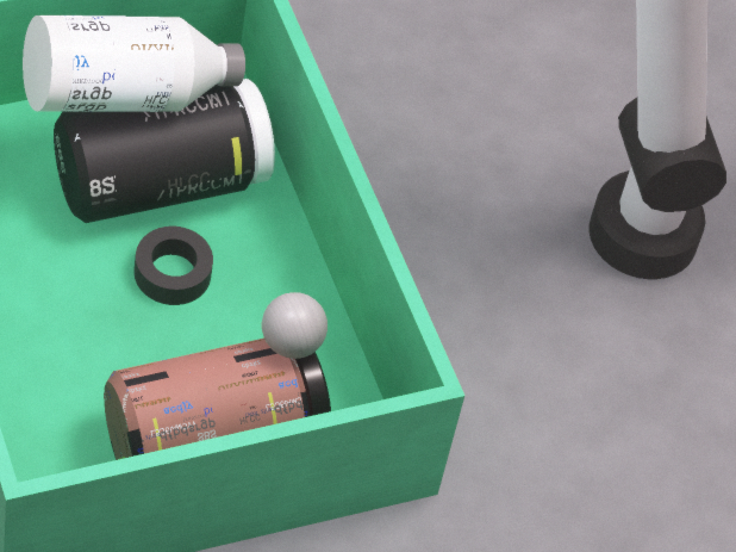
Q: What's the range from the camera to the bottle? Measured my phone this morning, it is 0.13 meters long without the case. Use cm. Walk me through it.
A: True size: about 15.5 cm
Edge pixels: (23, 63), (244, 63)
Apparent size = 244 - 23 = 221 px
Focal length: about 2680 px
Distance = focal length * true size / apparent size = 2680 * 15.5 / 221 = 188.0 cm
